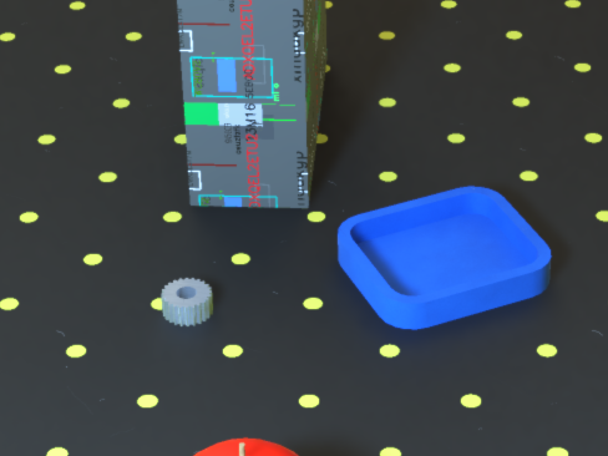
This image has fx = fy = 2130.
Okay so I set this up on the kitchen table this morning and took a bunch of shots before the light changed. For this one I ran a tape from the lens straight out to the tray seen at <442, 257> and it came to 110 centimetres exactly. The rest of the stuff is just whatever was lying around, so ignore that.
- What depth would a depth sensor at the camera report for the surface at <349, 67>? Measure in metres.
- about 1.264m
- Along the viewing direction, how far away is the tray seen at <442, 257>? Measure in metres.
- 1.1m
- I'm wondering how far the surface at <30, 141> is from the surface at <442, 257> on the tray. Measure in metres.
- about 0.258m
